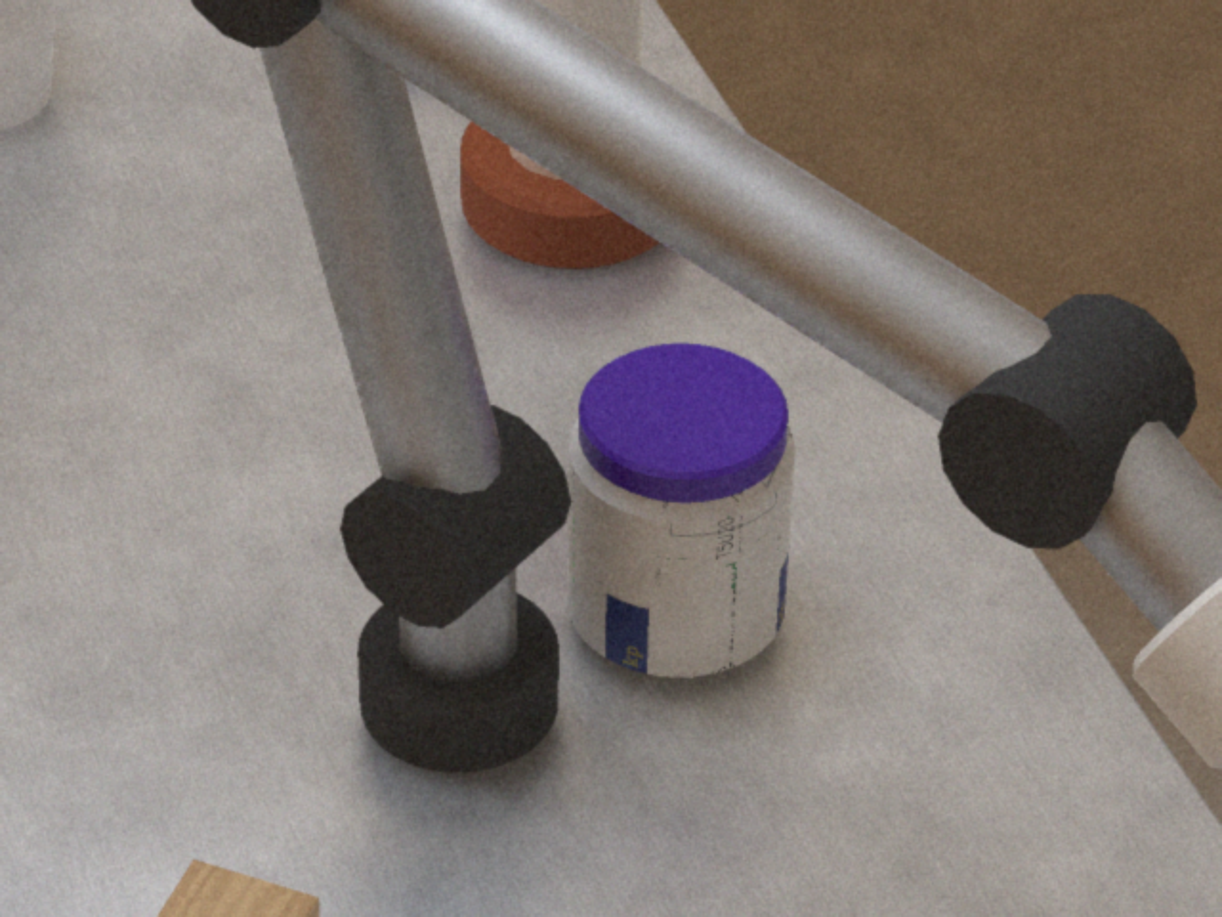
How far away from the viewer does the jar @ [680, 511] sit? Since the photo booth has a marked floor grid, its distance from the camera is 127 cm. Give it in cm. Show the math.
Depth ≈ 127.0 cm (from the question)
There's nothing to calculate: the depth is 127.0 cm.
